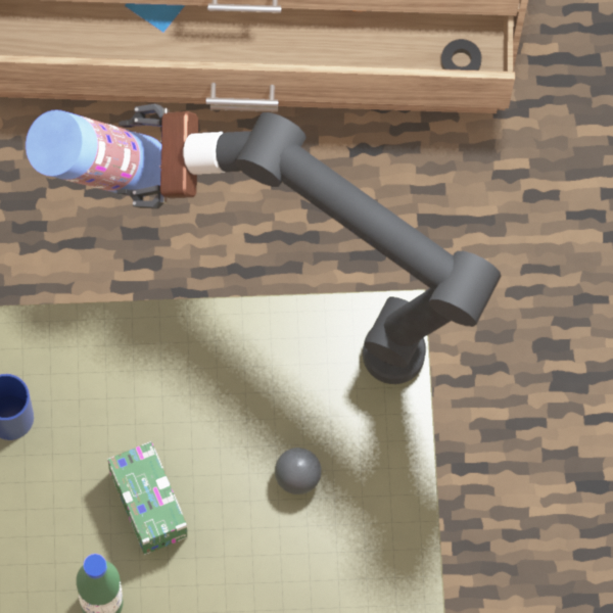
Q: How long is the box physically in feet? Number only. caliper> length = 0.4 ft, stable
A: 0.4
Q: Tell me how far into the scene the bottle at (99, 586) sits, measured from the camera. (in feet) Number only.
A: 12.6
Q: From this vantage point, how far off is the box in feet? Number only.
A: 13
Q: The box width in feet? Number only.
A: 0.2
